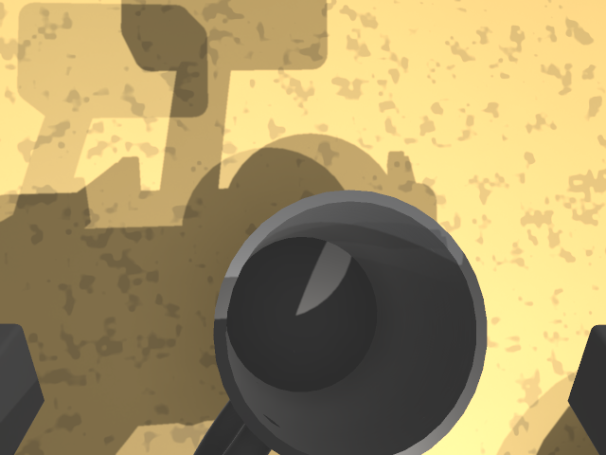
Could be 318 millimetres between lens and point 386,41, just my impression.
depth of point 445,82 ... 248 millimetres
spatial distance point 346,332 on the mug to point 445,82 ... 125 millimetres
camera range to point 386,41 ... 246 millimetres
